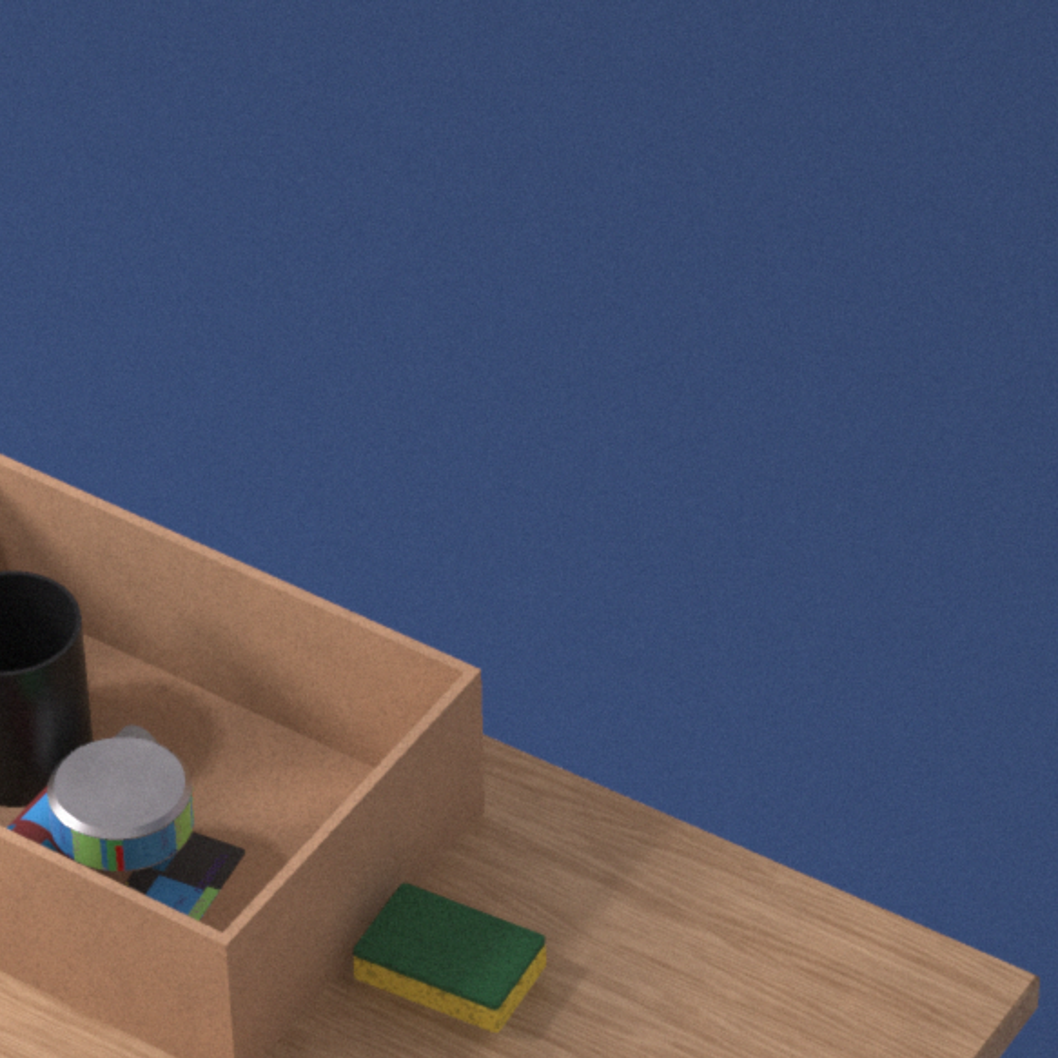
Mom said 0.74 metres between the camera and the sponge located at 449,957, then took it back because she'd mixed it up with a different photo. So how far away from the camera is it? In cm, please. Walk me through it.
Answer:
Real size ≈ 10.2 cm
Edges: (370, 926), (529, 987)
Size in the image = sqrt((529 - 370)^2 + (987 - 926)^2) = 170 px
Focal length ≈ 5710 px
Distance = focal length * real size / size in the image = 5710 * 10.2 / 170 = 342.6 cm
